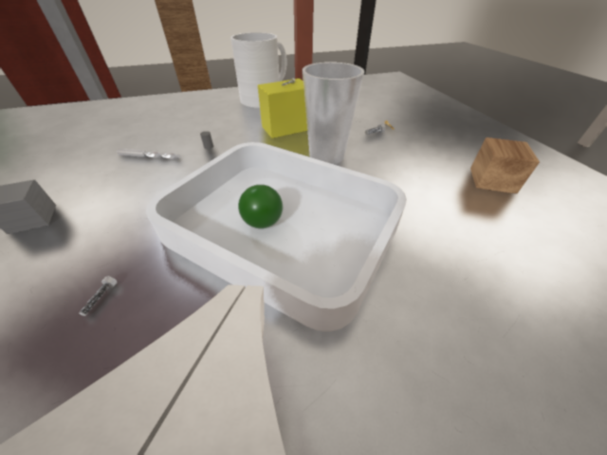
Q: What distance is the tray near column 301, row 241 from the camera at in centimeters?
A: About 25.5 centimetres.
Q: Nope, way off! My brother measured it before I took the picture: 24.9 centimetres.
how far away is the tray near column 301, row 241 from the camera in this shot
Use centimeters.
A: That's given as 24.9 centimetres.
